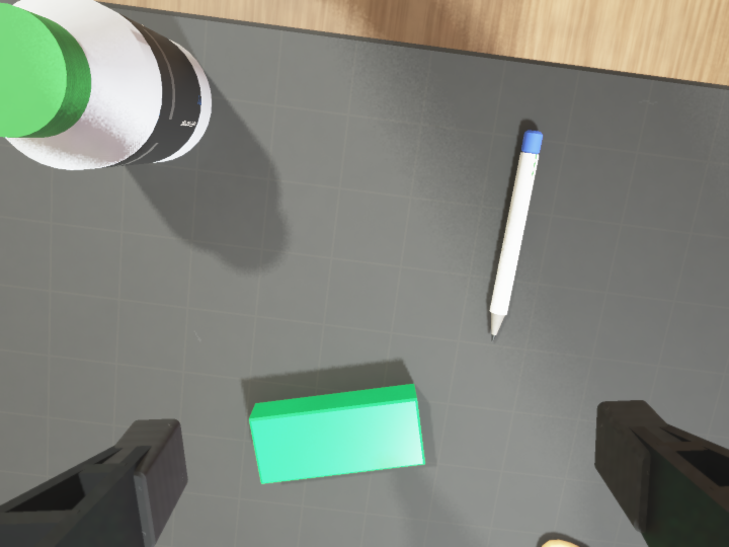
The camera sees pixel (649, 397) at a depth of 0.261 m.
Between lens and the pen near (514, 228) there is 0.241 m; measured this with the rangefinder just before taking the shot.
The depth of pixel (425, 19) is 0.867 m.
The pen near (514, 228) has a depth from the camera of 0.241 m.
